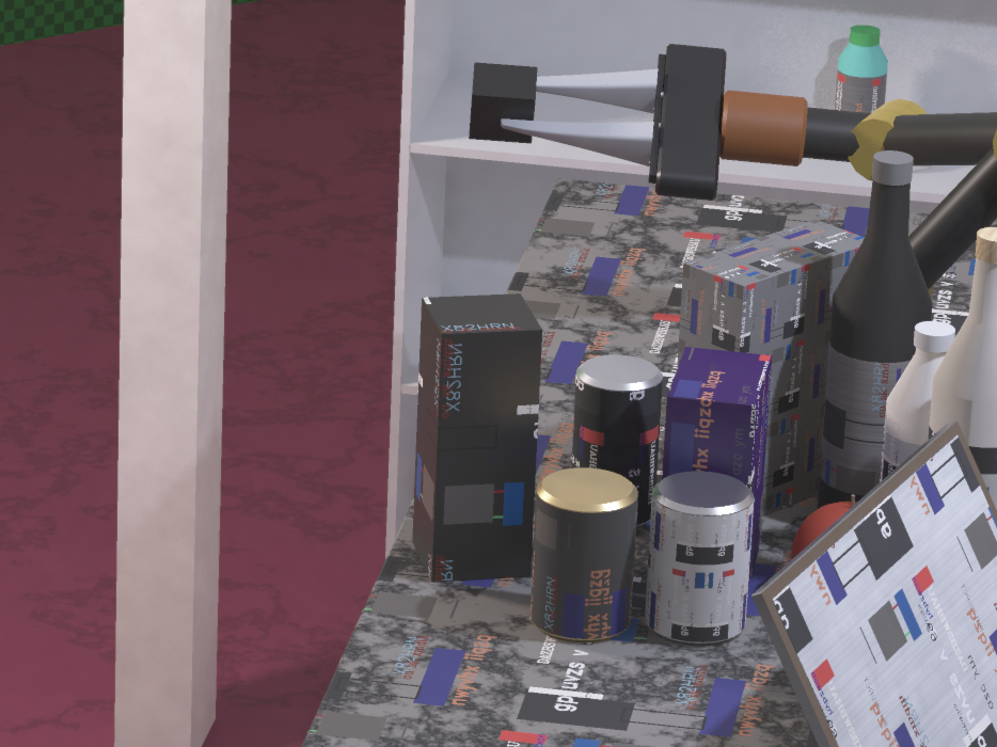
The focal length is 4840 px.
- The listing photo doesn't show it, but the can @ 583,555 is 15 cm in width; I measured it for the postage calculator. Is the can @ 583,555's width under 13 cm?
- Nope
